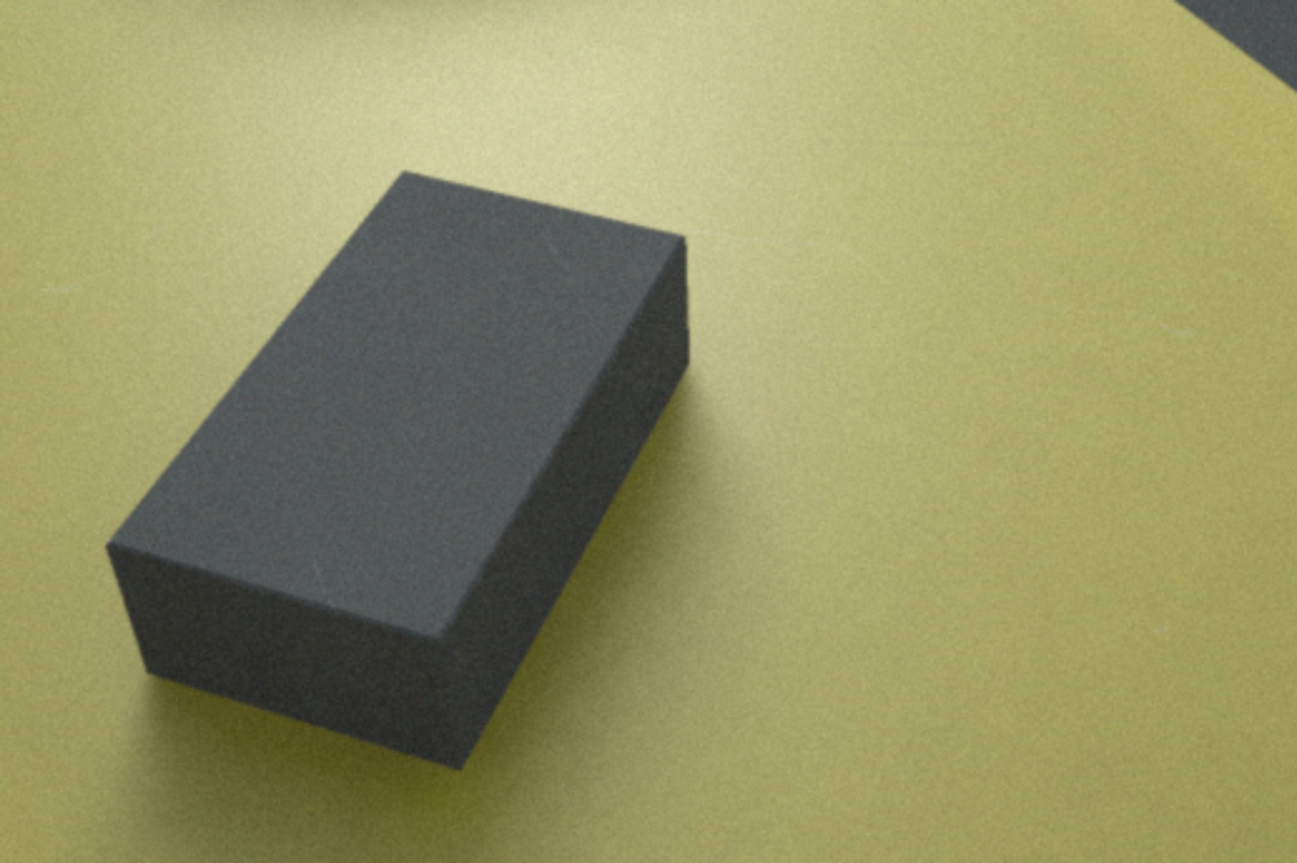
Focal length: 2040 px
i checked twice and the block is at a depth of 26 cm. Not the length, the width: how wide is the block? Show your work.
Depth ~ 26.0 cm (from the question)
Endpoints: (252, 362), (582, 548)
Apparent size = sqrt((582 - 252)**2 + (548 - 362)**2) = 379 px
Physical size = depth * apparent size / focal length = 26.0 * 379 / 2040 = 4.8 cm
